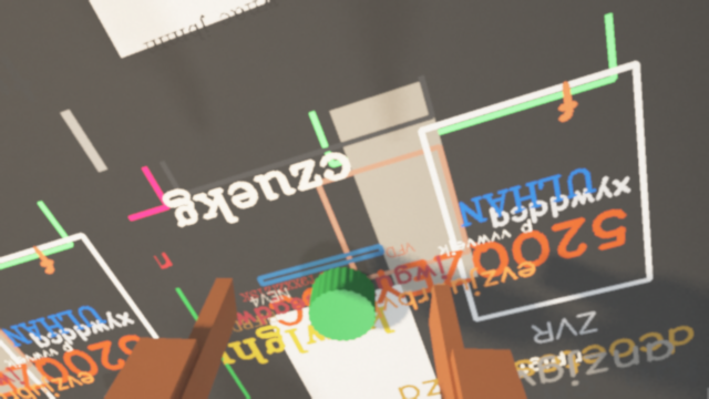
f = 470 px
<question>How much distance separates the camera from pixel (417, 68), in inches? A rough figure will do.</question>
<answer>About 7 in.</answer>
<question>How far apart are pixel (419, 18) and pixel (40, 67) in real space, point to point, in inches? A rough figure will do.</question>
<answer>About 6 in.</answer>
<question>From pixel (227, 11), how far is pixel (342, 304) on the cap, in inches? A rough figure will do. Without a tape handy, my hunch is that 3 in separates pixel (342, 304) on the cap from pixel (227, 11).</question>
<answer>About 5 in.</answer>
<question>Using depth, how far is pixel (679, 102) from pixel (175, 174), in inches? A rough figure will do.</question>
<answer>About 8 in.</answer>
